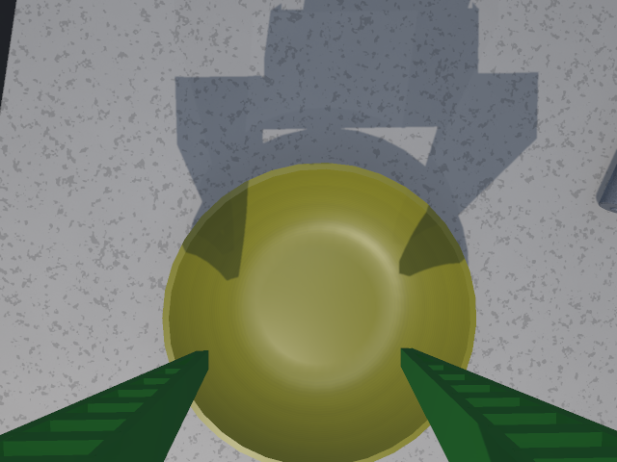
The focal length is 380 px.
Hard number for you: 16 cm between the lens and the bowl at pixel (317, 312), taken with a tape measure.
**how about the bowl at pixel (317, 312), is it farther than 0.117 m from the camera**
yes

